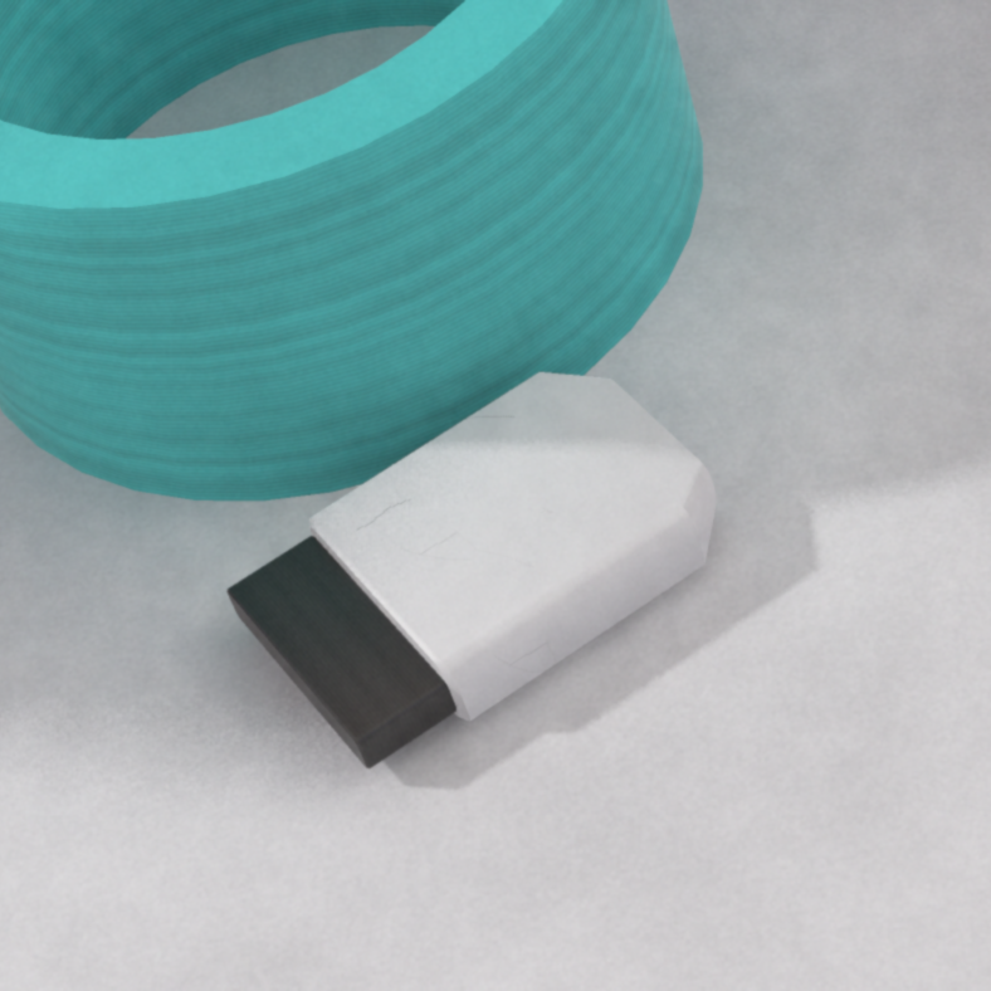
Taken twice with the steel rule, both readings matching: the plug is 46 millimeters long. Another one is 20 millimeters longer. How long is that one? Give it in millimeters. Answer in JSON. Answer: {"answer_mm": 66}
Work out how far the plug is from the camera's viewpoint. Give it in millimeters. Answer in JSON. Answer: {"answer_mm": 307}
